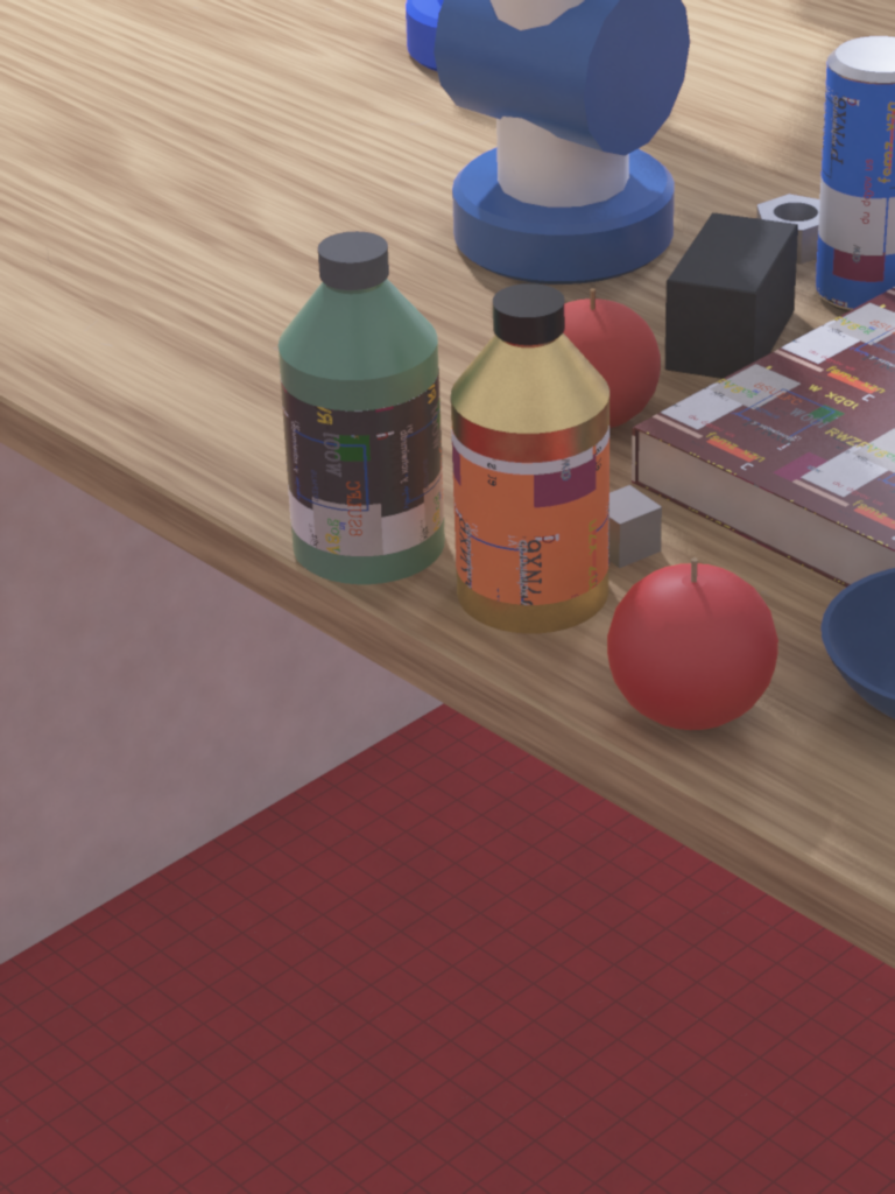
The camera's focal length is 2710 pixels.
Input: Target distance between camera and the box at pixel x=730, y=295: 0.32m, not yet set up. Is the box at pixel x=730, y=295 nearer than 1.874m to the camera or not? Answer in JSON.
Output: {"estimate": true}
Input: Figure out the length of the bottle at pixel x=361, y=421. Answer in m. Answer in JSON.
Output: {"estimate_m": 0.157}
